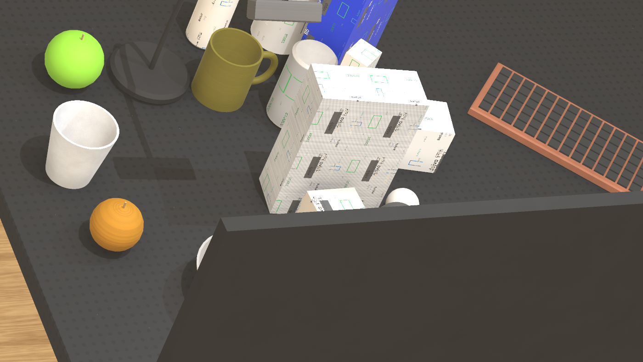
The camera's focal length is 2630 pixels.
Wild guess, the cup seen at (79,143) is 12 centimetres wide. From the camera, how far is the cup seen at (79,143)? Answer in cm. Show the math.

True span ≈ 8.0 cm
Endpoints: (51, 127), (103, 161)
Span in the image = √((103 - 51)² + (161 - 127)²) = 62 px
Depth = focal length · true span / span in the image = 2630 · 8.0 / 62 = 339.4 cm
